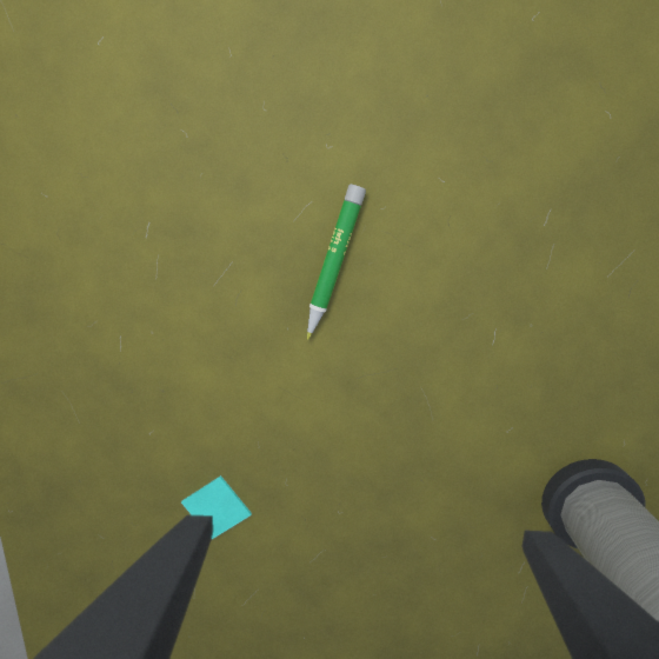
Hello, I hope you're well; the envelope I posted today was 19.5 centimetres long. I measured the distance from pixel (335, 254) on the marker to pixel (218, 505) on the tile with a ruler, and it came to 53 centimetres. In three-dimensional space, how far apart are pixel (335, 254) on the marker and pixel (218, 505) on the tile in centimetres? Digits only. 53
